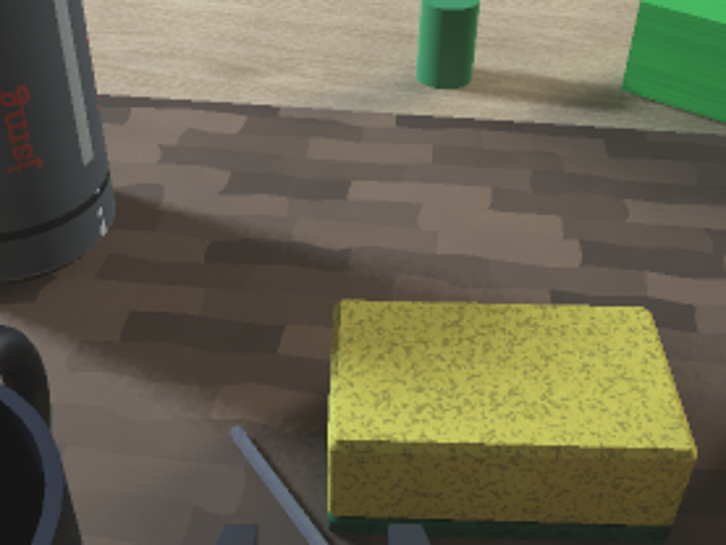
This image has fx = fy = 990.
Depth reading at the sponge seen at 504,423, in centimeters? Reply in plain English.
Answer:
Its depth is about 23.6 cm.
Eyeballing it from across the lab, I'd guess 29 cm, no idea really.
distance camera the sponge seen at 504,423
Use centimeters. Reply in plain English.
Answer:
23.6 cm from the camera.
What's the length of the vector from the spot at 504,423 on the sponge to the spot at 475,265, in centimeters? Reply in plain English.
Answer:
Approximately 11.3 cm.
